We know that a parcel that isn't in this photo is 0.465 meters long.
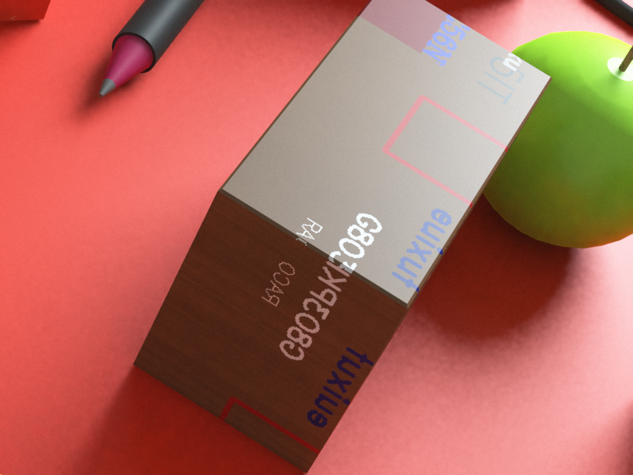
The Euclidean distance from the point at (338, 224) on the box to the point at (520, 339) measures 0.131 meters.
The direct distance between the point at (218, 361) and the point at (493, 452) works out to 0.098 meters.
